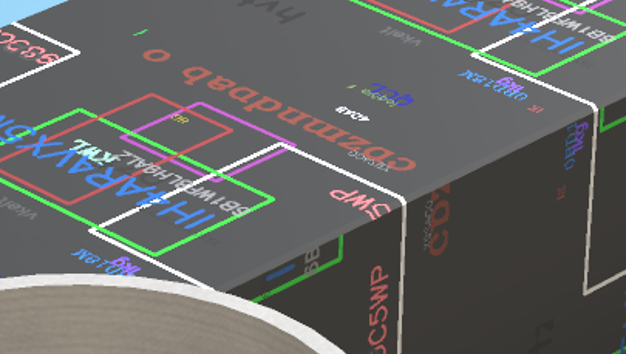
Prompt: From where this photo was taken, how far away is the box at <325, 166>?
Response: roughly 604 mm

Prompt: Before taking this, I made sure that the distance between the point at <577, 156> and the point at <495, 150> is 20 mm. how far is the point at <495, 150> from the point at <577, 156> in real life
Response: 20 mm

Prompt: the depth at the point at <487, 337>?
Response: roughly 620 mm

